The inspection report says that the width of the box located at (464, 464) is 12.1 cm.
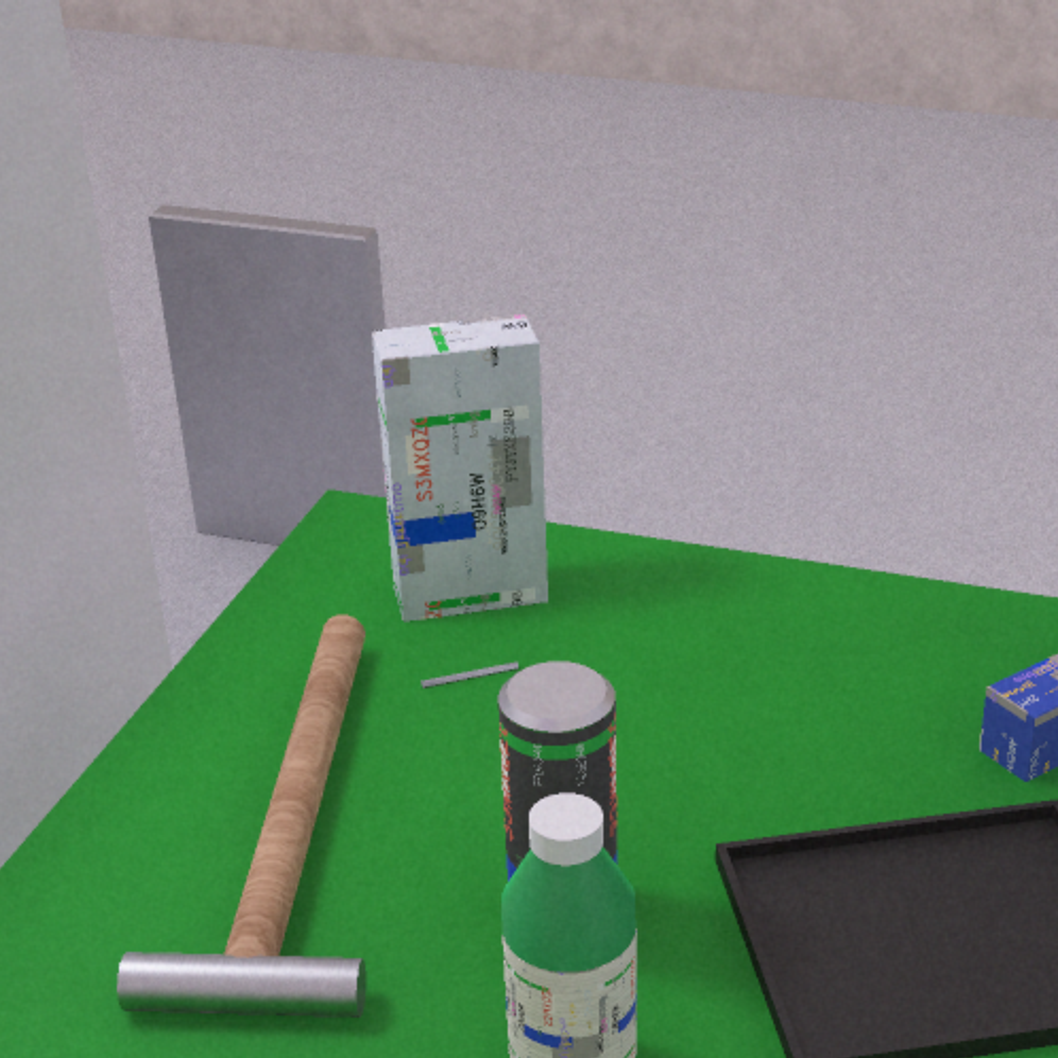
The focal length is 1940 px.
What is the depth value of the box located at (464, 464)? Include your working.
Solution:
Real size ≈ 12.1 cm (your figure)
Edges: (386, 474), (542, 461)
Apparent size = √((542 - 386)² + (474 - 461)²) = 157 px
Distance = focal length · real size / apparent size = 1940 · 12.1 / 157 = 149.5 cm
